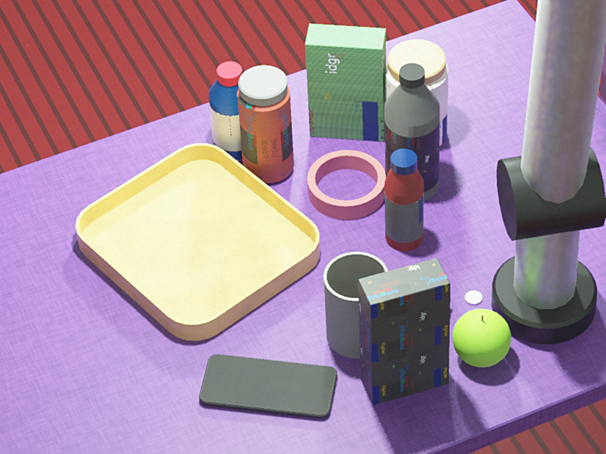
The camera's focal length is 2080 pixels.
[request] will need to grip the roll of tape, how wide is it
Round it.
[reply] ~9 centimetres
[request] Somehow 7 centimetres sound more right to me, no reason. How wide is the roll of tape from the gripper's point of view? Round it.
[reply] ~9 centimetres
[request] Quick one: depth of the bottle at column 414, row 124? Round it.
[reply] ~240 centimetres
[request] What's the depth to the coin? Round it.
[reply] ~237 centimetres
